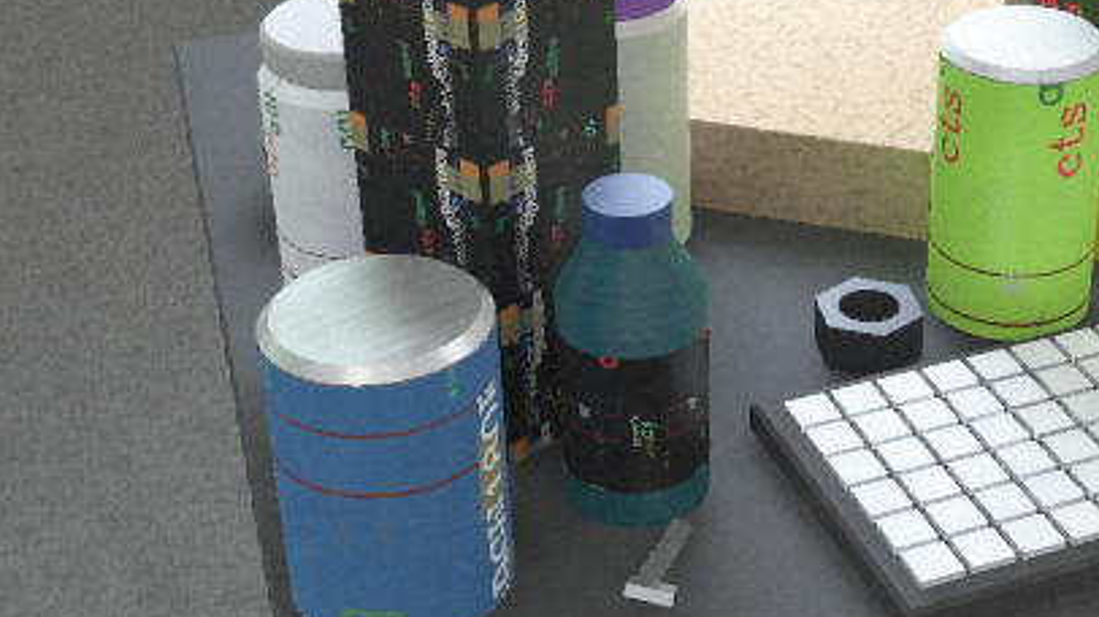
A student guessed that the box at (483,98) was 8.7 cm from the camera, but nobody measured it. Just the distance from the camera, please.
68.4 cm.

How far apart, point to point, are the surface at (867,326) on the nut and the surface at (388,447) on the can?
23.5 cm.

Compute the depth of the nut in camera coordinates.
80.5 cm.

